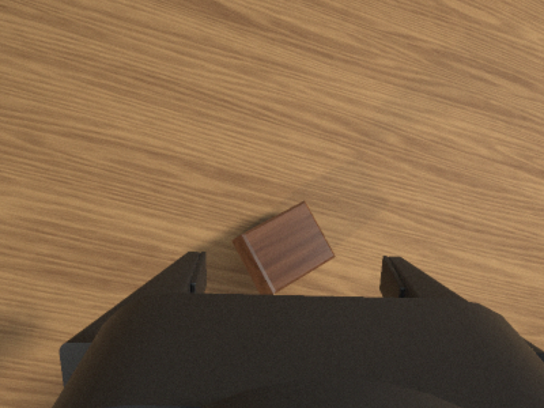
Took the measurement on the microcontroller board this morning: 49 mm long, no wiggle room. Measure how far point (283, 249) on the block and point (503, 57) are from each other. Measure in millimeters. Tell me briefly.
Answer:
224 mm or so.
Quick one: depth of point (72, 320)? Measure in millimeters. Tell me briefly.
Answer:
Estimated at 214 mm.
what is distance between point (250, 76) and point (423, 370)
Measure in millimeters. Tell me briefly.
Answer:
Somewhere around 217 mm.
